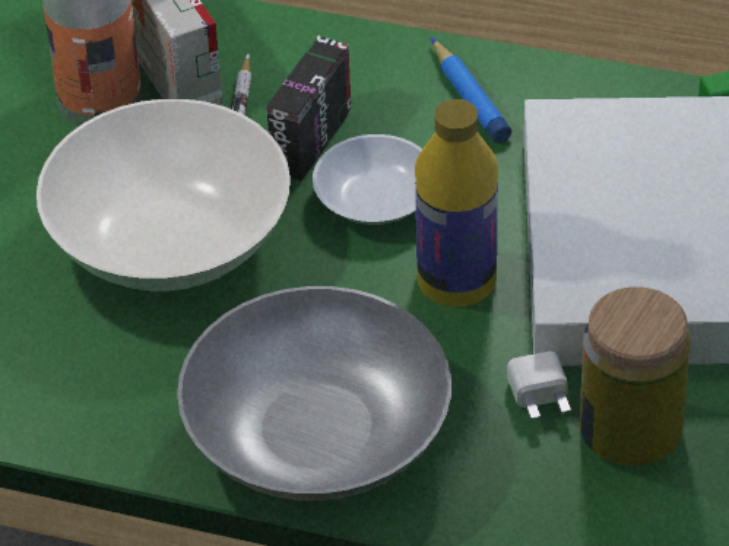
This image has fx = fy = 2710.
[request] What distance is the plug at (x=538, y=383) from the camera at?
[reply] 1.89 m
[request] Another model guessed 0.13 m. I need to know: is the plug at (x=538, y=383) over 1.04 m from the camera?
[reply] yep
